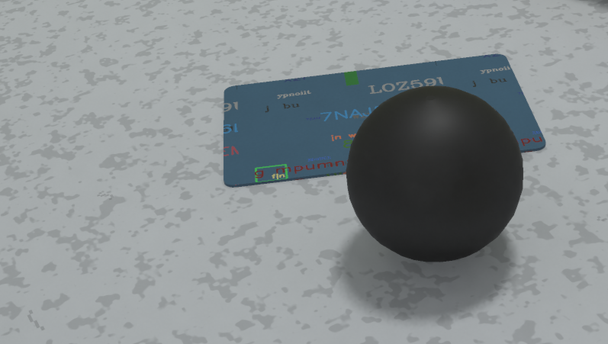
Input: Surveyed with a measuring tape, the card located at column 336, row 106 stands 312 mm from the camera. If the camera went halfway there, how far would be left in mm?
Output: Going by the figure you gave, it's 156 mm.
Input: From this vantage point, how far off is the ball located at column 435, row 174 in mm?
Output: It's 225 mm away.
